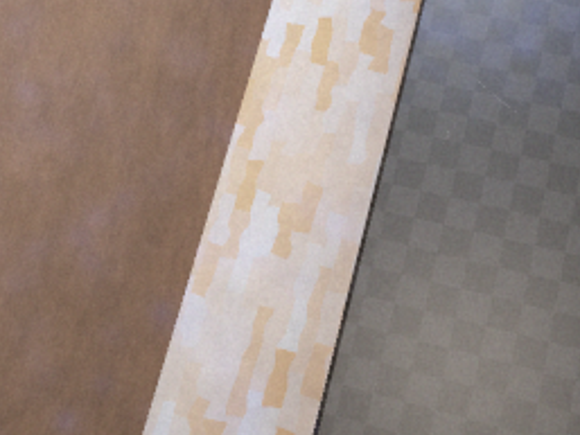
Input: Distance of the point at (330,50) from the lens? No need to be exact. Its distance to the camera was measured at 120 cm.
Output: I'll go with the given 120 cm.
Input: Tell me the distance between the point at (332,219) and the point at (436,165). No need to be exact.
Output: Straight line: 84 cm.
